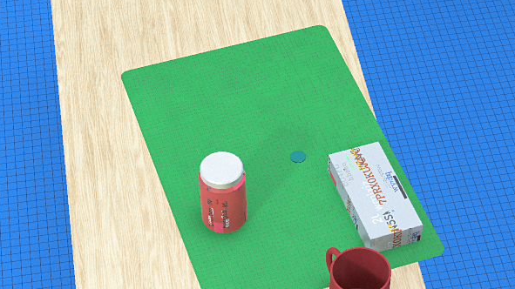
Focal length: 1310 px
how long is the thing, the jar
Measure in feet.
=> about 0.4ft
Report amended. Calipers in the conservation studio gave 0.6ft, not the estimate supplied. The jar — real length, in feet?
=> 0.6ft
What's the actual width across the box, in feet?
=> about 0.4ft
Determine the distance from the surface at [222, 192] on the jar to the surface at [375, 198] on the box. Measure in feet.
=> about 1.1ft
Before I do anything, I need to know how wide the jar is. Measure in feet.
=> about 0.3ft
